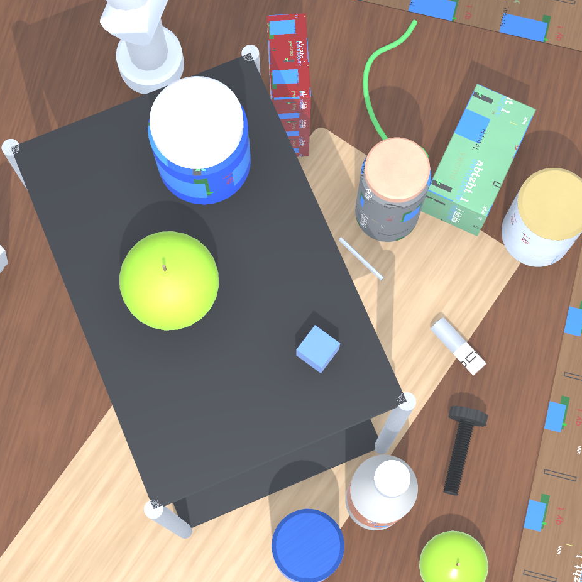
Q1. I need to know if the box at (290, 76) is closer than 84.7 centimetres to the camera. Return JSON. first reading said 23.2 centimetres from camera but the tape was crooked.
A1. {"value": false}

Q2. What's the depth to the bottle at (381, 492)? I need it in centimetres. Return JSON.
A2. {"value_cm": 108.4}

